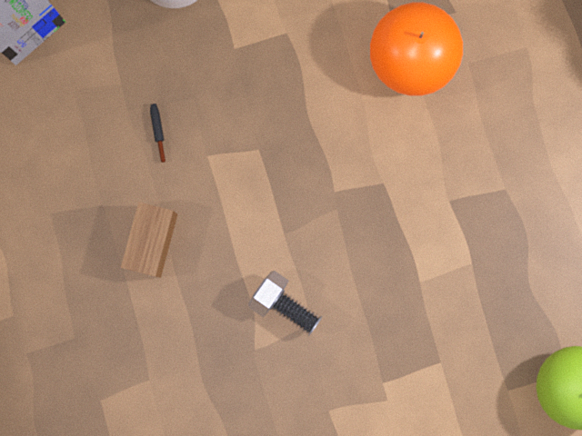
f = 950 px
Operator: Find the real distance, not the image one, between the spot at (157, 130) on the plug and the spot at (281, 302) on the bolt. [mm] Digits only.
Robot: 175
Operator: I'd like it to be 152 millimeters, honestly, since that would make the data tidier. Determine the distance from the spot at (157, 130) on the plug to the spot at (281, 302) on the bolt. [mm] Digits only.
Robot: 175
